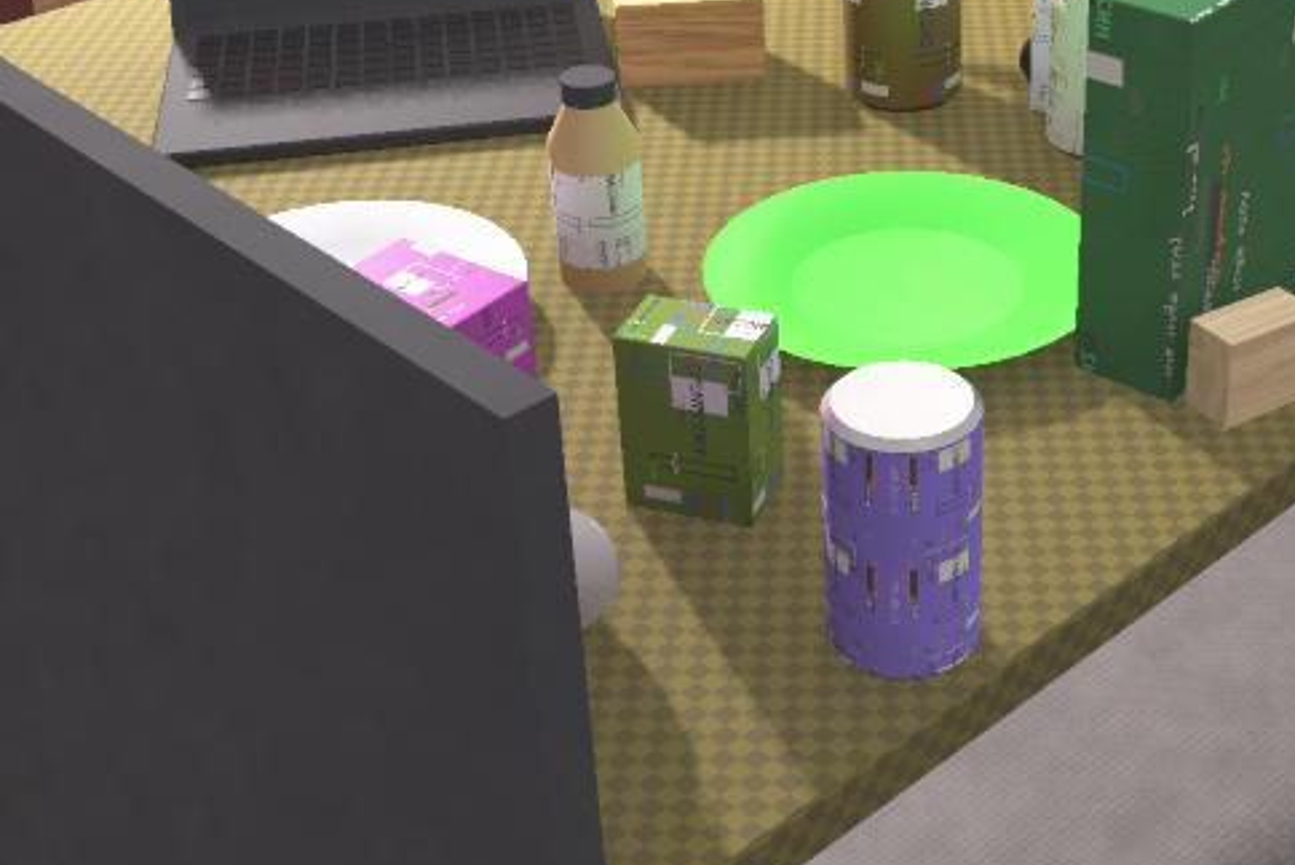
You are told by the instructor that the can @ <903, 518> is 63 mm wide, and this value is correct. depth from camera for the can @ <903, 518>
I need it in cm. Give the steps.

True span = 6.3 cm (given)
Opposite edges: (825, 520), (980, 520)
Span in the image = 980 - 825 = 155 px
Focal length ≈ 2070 px
Distance = focal length × true span / span in the image = 2070 × 6.3 / 155 = 84.1 cm
